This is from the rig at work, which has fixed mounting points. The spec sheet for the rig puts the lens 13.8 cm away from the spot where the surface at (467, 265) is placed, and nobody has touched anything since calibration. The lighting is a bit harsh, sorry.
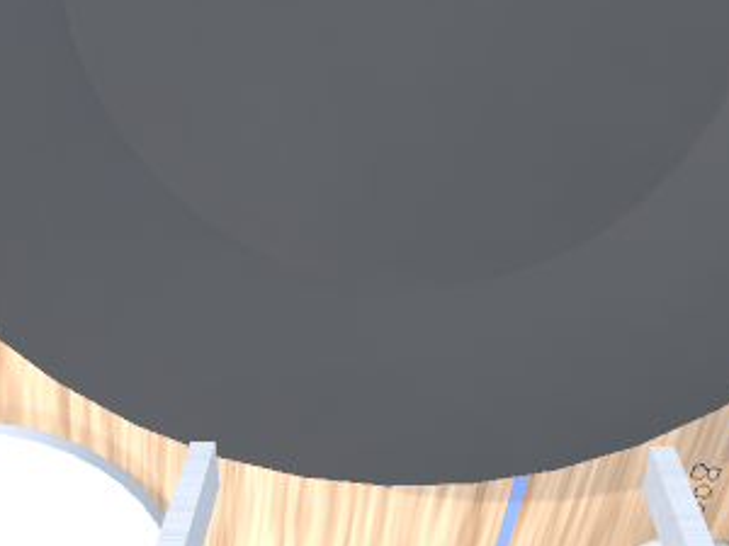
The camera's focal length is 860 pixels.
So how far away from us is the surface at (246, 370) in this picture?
About 14.4 cm
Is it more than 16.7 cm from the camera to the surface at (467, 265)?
No
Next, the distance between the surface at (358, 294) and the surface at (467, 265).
About 1.8 cm
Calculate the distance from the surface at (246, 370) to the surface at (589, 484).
About 7 cm
